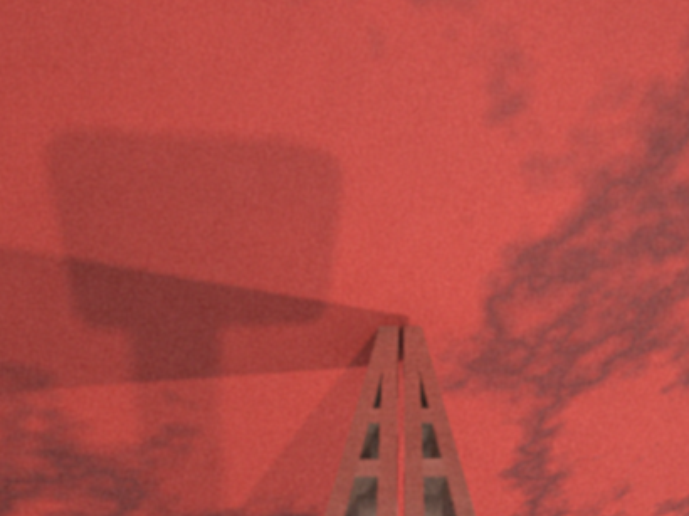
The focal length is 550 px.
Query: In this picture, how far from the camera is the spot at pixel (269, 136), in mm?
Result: Approximately 96mm
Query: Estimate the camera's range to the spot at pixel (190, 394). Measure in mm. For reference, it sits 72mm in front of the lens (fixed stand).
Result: 72mm
